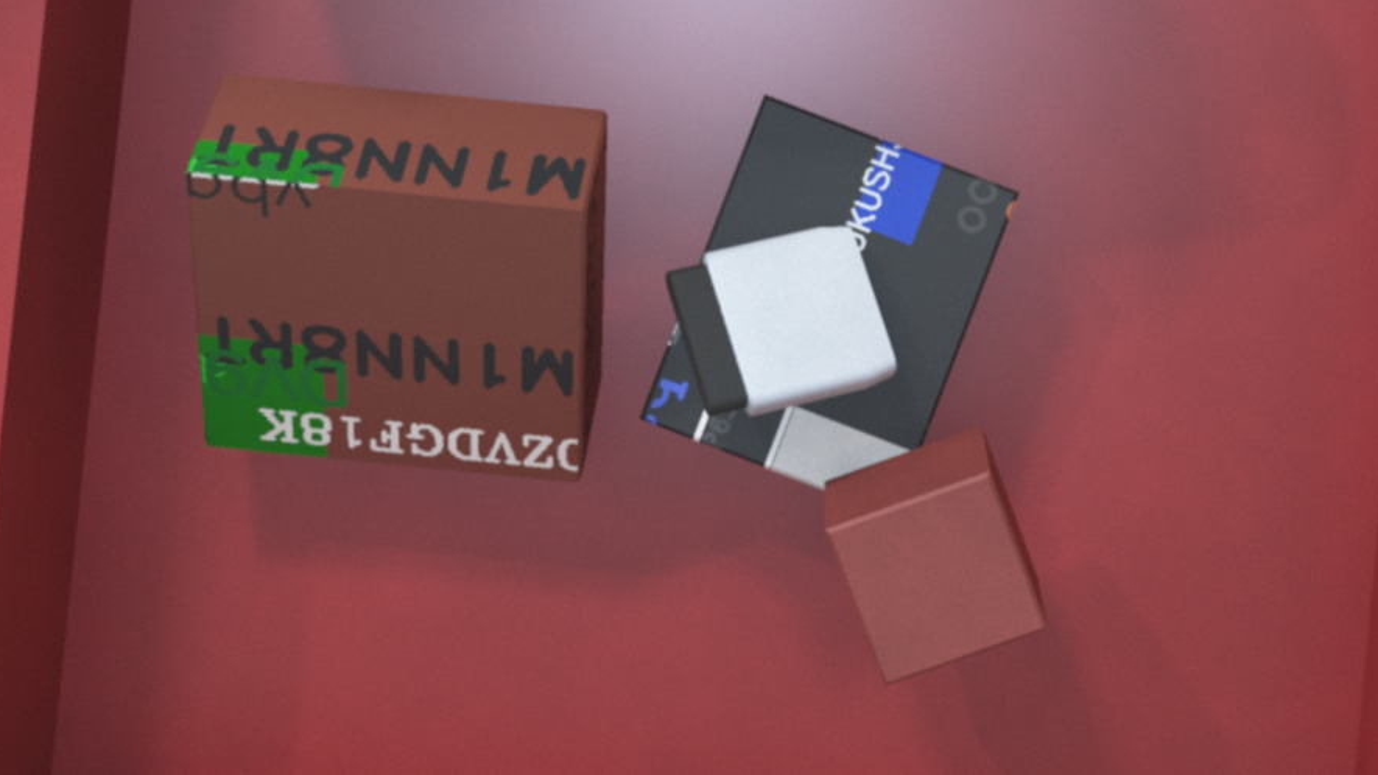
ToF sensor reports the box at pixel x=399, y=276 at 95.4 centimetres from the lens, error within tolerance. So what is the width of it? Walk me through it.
Depth ≈ 95.4 cm (your figure)
Edge pixels: (191, 257), (602, 297)
Size in pixels = sqrt((602 - 191)^2 + (297 - 257)^2) = 413 px
Focal length ≈ 3510 px
Actual size = depth * size in pixels / focal length = 95.4 * 413 / 3510 = 11.2 cm
